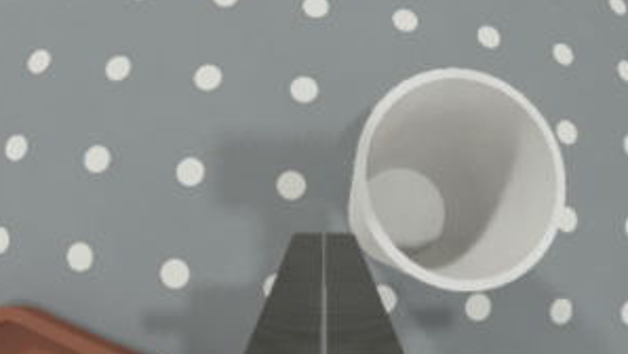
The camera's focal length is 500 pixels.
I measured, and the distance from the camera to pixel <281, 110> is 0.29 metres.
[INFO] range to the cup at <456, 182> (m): 0.26
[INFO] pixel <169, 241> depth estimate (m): 0.27
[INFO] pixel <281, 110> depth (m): 0.29
